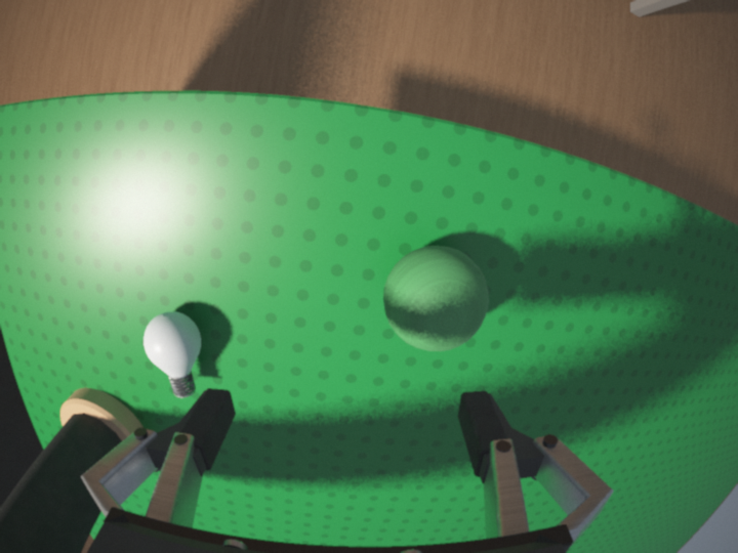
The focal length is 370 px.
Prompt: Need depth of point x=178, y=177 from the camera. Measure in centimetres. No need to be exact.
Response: 20 centimetres.

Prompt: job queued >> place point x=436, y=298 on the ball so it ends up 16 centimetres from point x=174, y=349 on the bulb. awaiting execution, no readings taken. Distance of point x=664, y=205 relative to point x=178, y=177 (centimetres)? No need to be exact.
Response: 33 centimetres.

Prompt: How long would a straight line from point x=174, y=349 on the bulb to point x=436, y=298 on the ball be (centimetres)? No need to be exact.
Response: 15 centimetres.

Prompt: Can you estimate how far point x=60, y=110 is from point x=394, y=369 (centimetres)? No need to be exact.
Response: 29 centimetres.

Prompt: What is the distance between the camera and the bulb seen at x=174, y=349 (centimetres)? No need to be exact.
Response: 20 centimetres.

